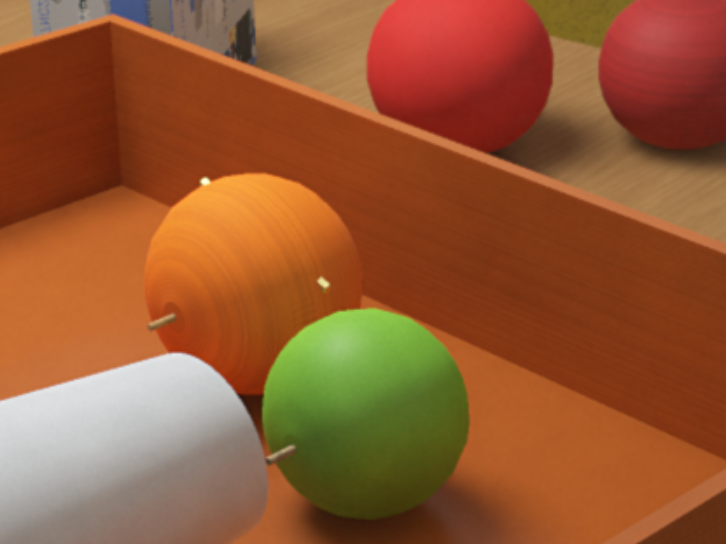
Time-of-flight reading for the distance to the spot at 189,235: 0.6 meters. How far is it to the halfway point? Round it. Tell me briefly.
It works out to 0.3 meters.

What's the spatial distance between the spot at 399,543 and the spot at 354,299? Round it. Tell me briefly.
I get 0.08 meters.

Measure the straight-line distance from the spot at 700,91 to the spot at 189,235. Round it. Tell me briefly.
I get 0.25 meters.

